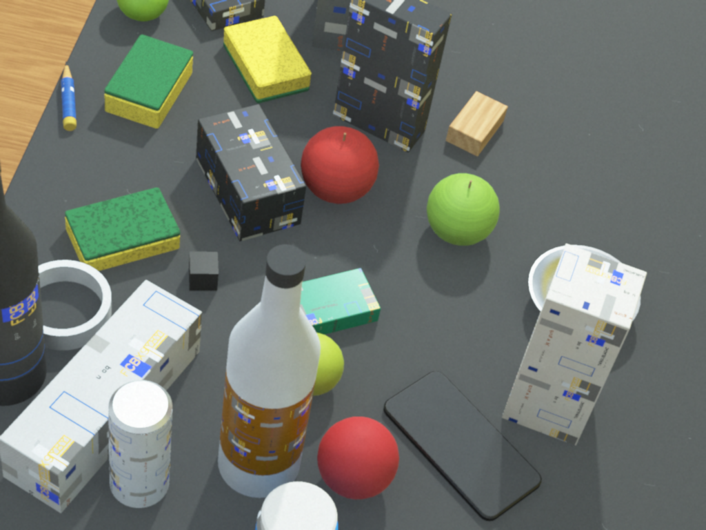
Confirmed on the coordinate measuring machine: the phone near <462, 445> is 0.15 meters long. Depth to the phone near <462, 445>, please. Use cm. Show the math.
True span = 15.0 cm (given)
Opposite edges: (409, 386), (517, 503)
Span in pixels = sqrt((517 - 409)^2 + (503 - 386)^2) = 159 px
Focal length: about 1450 px
Depth = focal length * true span / span in pixels = 1450 * 15.0 / 159 = 136.8 cm
